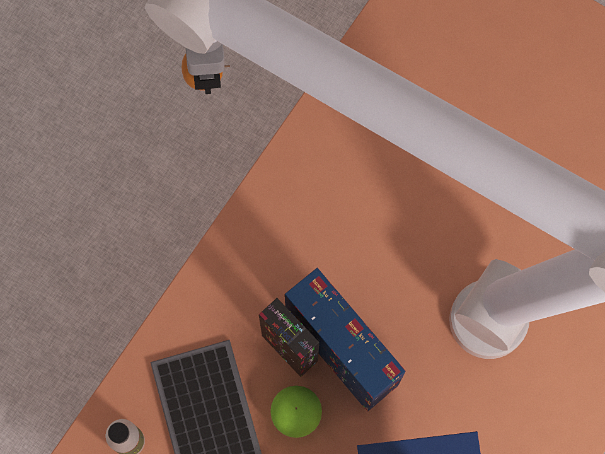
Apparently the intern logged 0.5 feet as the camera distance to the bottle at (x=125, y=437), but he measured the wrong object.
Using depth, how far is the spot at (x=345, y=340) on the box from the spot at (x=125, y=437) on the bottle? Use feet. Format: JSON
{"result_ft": 1.2}

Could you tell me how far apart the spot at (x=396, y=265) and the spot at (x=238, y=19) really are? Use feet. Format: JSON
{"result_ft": 2.3}

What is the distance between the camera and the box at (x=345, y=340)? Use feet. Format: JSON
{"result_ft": 6.5}

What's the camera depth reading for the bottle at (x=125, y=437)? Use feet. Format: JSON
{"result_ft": 6.5}

